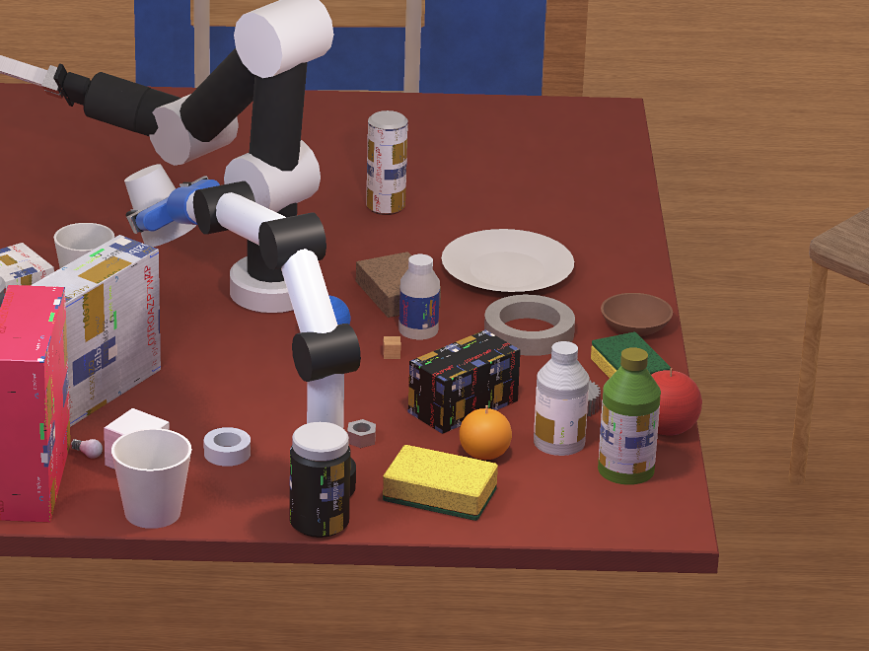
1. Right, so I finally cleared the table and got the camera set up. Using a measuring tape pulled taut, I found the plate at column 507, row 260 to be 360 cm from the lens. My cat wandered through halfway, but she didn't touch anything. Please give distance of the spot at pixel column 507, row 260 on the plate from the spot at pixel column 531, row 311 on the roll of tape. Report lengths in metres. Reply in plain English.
It comes to 0.14 metres.
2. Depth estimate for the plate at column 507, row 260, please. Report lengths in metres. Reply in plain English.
Depth: 3.6 metres.
